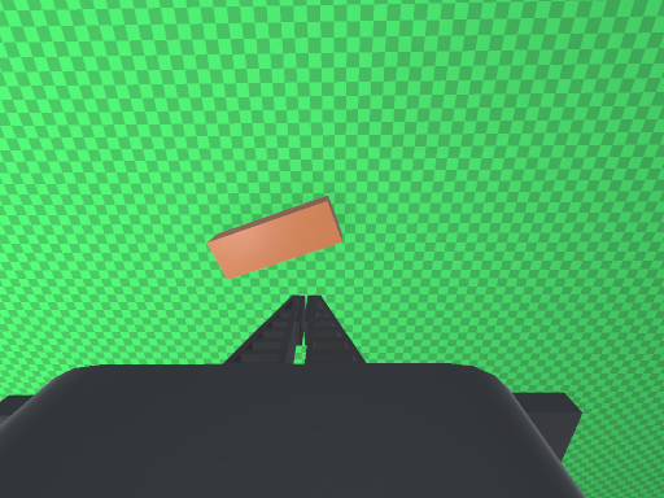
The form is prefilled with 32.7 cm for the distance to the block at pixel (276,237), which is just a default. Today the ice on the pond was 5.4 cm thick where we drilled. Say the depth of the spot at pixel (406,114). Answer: About 21.3 cm.
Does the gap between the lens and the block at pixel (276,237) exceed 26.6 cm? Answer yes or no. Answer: No.
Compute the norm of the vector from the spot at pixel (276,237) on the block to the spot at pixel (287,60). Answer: About 12.7 cm.
